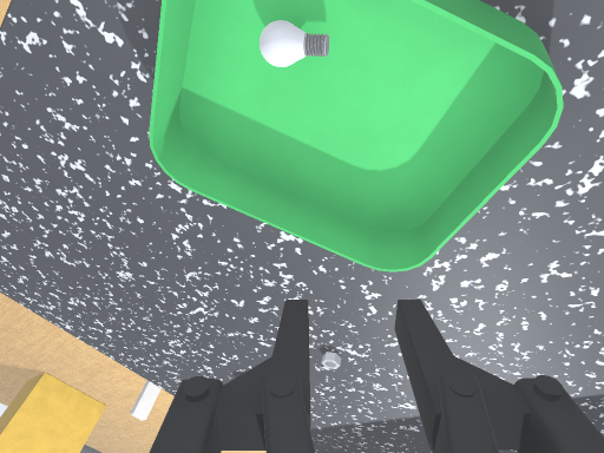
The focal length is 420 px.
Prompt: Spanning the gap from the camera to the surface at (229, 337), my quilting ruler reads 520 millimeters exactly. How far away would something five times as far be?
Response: 2600 millimeters.

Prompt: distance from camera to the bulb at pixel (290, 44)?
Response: 227 millimeters.

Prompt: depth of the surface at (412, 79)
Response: 245 millimeters.

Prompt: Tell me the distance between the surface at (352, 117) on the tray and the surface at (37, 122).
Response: 259 millimeters.

